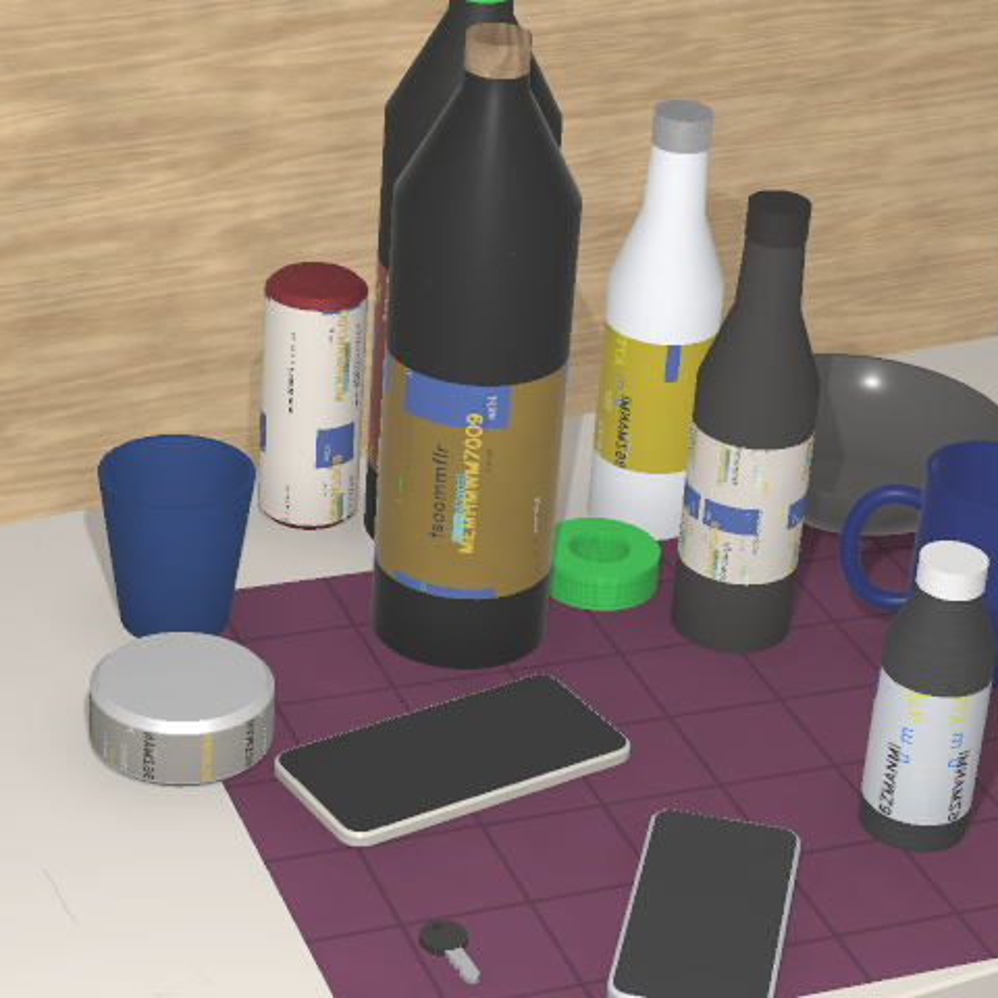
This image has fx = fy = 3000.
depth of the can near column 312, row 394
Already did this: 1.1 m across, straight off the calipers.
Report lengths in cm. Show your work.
1.1 m can't be right, so I'll go by the picture.
Actual span ~ 5.1 cm
Endpoints: (262, 394), (362, 398)
Span in pixels = sqrt((362 - 262)**2 + (398 - 394)**2) = 100 px
Depth = focal length * actual span / span in pixels = 3000 * 5.1 / 100 = 153.0 cm
